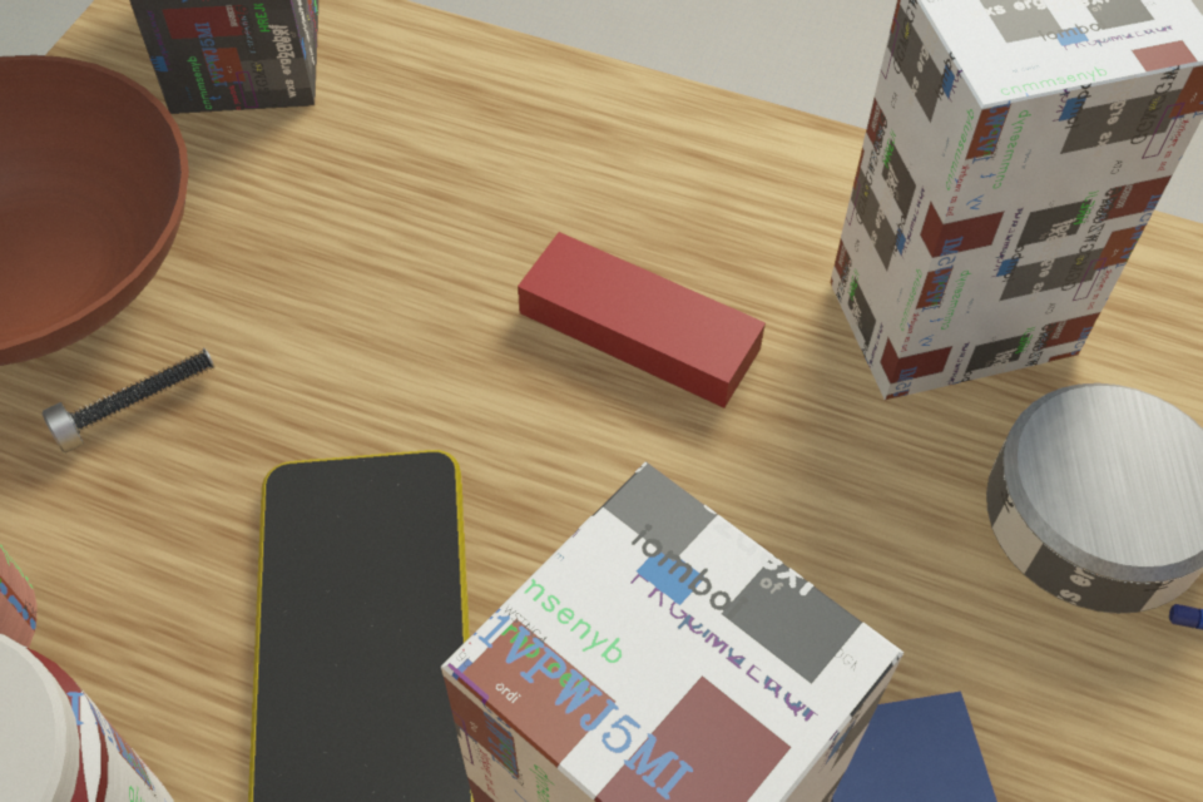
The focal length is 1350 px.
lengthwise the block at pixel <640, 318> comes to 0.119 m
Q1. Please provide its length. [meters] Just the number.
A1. 0.119

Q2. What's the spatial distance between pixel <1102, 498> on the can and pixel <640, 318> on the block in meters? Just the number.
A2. 0.224

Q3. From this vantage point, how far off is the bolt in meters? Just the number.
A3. 0.633

